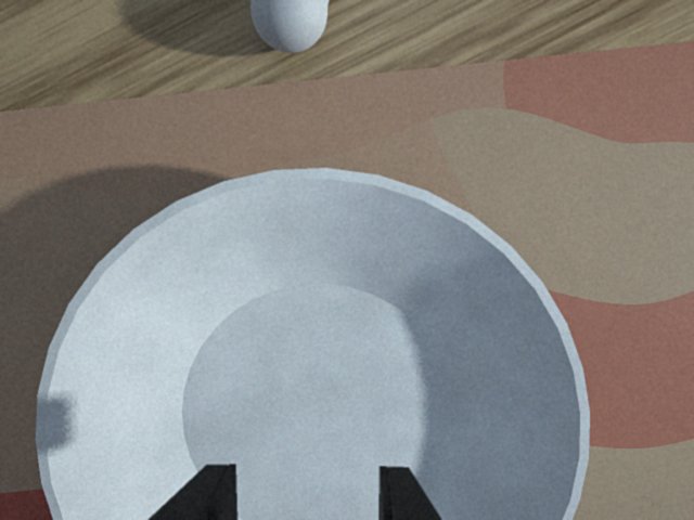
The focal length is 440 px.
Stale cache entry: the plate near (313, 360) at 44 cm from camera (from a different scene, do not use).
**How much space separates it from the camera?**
15 cm.

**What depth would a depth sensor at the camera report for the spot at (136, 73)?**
14 cm.

